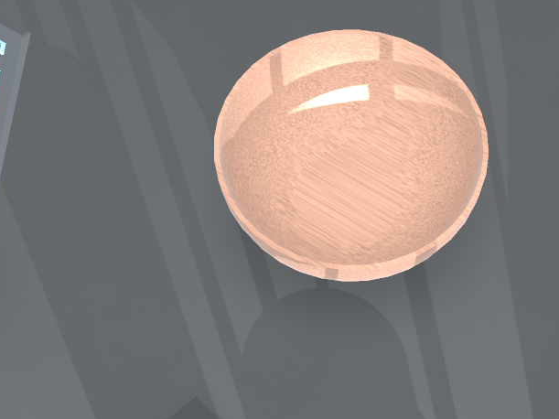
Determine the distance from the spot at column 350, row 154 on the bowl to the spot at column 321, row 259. Just about 7.8 centimetres.
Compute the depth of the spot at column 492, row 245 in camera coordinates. Approximately 117.7 centimetres.
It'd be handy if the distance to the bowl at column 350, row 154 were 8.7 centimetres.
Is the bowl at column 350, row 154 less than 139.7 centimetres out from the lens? yes
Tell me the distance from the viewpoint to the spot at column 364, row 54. Somewhere near 118.2 centimetres.
